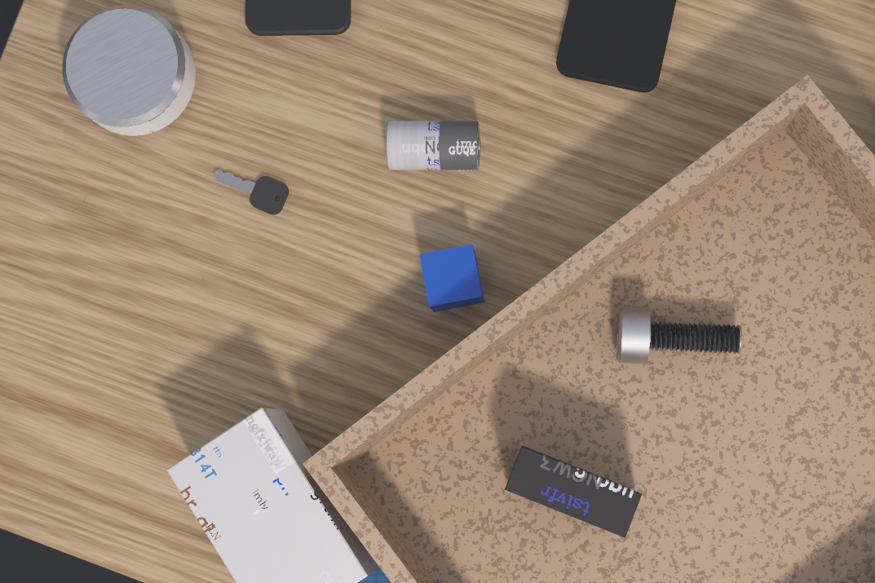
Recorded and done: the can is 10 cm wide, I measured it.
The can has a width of 10 cm.
